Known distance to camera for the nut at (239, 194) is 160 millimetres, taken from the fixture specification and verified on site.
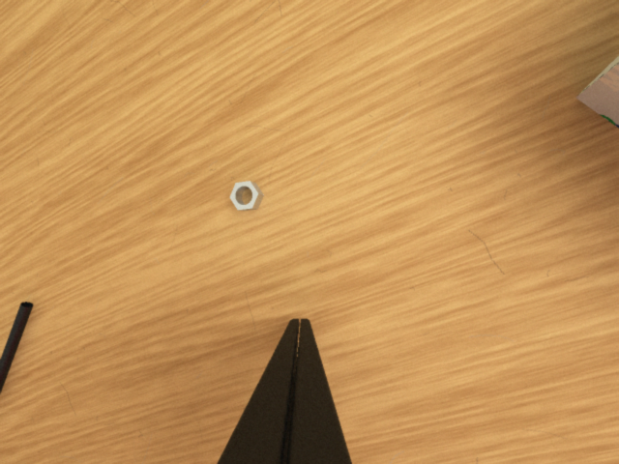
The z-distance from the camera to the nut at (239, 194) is 160 millimetres.
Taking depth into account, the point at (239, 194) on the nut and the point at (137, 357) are 107 millimetres apart.
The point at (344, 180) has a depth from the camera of 149 millimetres.
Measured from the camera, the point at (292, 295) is 155 millimetres away.
